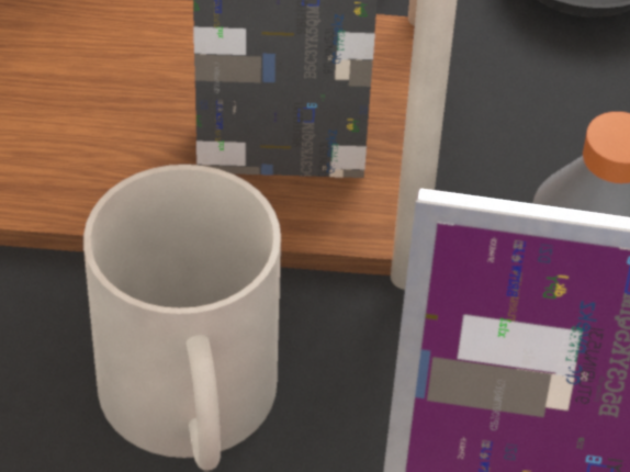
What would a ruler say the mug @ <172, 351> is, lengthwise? around 5 inches
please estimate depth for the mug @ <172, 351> About 32 inches.
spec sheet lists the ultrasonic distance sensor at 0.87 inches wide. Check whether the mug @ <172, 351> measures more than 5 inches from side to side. Nope.
